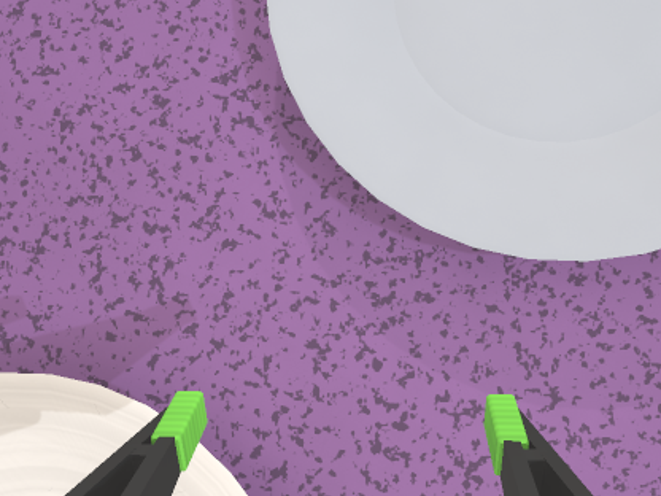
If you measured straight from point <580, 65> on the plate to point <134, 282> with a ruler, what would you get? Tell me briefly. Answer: Approximately 21.2 cm.
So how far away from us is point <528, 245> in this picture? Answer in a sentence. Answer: That's 22.6 cm.
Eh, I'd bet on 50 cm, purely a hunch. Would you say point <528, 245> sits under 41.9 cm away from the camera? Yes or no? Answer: Yes.
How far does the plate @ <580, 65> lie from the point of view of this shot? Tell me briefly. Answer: About 25 cm.
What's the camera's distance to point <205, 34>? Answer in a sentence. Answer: The camera is 28.7 cm from point <205, 34>.
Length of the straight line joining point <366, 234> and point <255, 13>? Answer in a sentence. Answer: My estimate is 11.3 cm.
